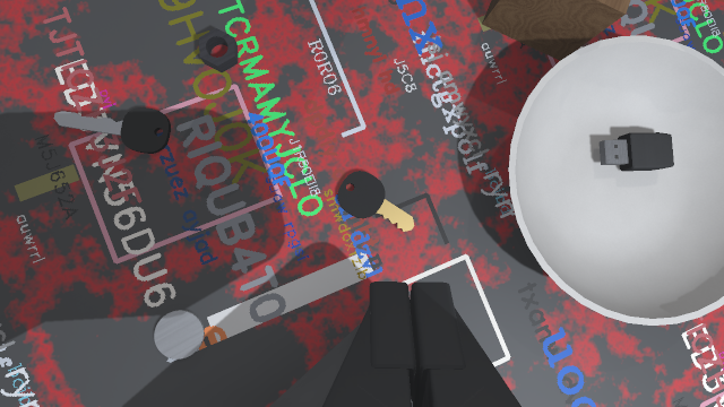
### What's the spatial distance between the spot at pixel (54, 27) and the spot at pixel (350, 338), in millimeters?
About 202 millimetres

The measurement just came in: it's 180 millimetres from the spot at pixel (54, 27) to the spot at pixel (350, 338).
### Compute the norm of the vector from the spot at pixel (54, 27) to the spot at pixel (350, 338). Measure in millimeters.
180 millimetres

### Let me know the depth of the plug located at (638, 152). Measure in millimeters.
About 180 millimetres

